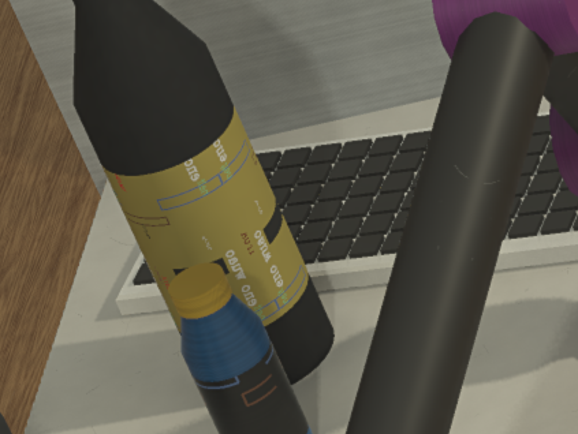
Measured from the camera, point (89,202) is 4.69 meters away.
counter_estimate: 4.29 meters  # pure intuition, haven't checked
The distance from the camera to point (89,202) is 4.69 meters.
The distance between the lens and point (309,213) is 3.15 meters.
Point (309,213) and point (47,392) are 0.17 meters apart.
